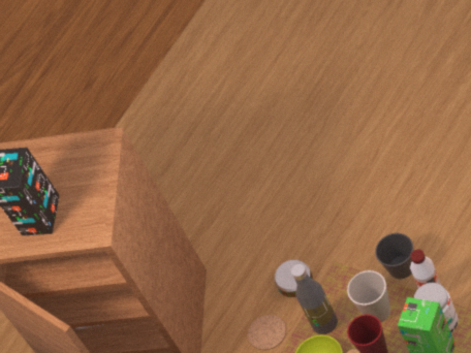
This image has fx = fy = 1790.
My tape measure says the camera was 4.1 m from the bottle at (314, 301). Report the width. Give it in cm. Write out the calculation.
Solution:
Depth ≈ 410.0 cm (given)
Edges: (301, 304), (323, 293)
Apparent size = √((323 - 301)² + (304 - 293)²) = 25 px
Actual size = depth · apparent size / focal length = 410.0 · 25 / 1790 = 5.7 cm
